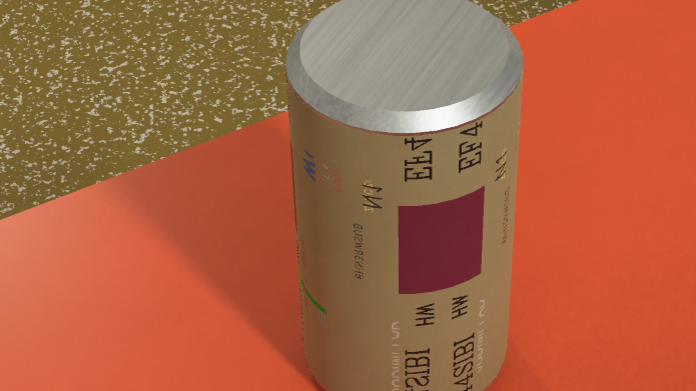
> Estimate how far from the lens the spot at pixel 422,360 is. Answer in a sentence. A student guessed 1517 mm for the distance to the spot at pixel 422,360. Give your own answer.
The camera sees the spot at pixel 422,360 at a depth of 489 mm.
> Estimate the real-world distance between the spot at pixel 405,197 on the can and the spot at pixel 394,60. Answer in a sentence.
As the crow flies, the spot at pixel 405,197 on the can to the spot at pixel 394,60 is 38 mm.
